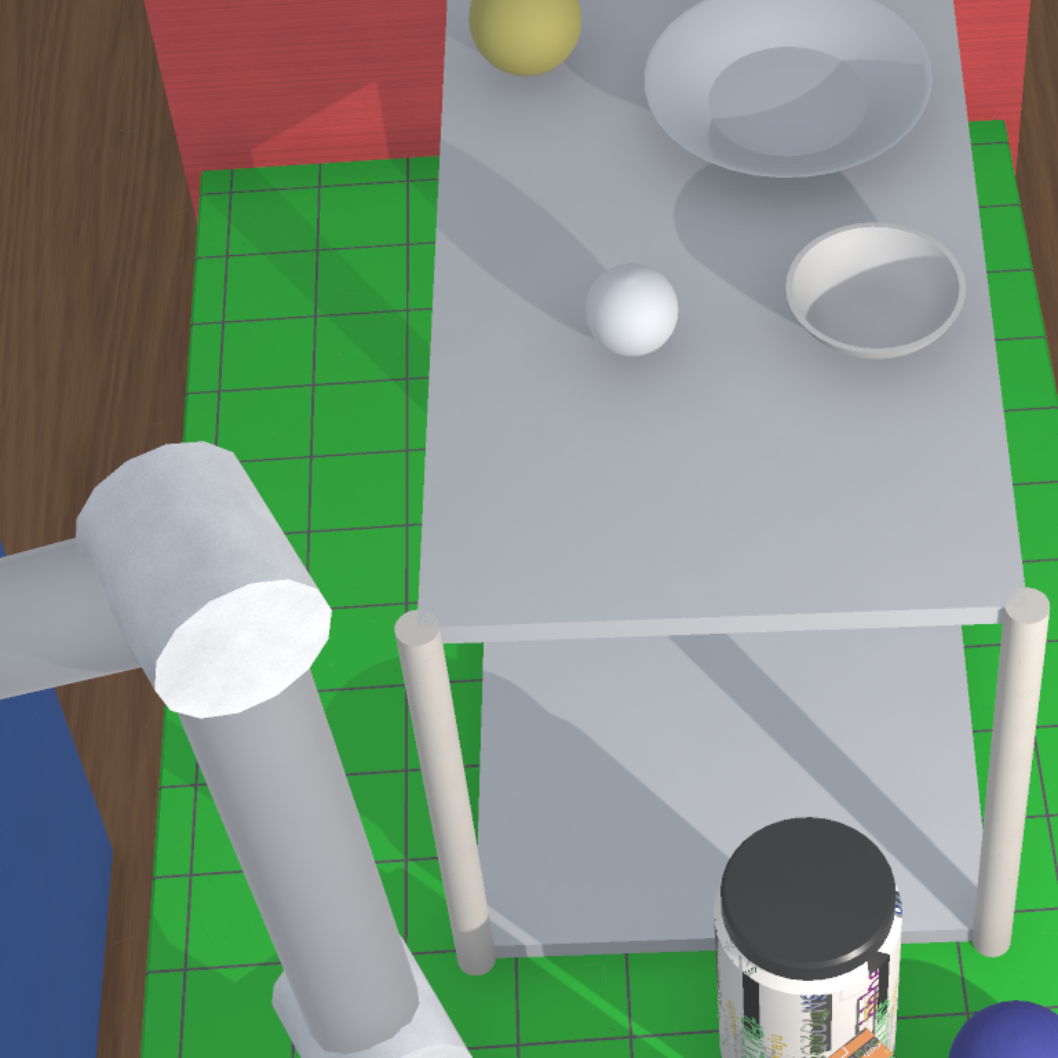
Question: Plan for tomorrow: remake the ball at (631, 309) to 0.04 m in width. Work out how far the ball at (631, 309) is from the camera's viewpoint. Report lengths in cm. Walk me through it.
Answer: Real size ≈ 4.1 cm
Edges: (586, 309), (677, 309)
Size in the image = 677 - 586 = 91 px
Focal length ≈ 2780 px
Depth = focal length · real size / size in the image = 2780 · 4.1 / 91 = 125.3 cm
